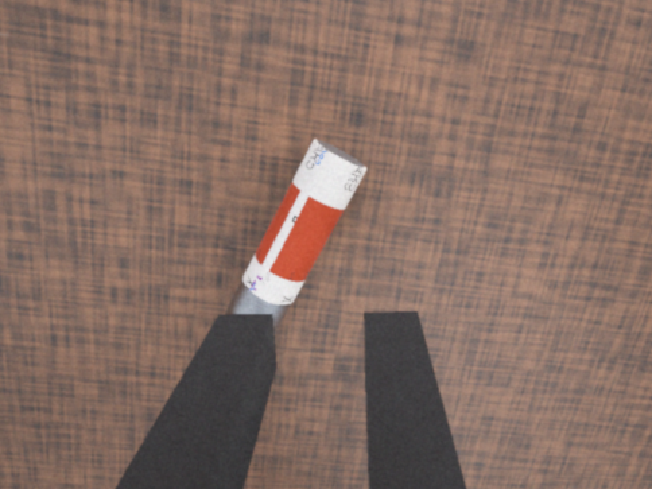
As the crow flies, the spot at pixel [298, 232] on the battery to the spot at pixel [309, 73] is 4.9 cm.
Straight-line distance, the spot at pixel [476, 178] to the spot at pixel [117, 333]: 13.7 cm.
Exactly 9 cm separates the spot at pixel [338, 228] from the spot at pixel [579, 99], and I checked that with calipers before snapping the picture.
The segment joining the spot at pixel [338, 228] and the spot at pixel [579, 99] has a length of 9 cm.
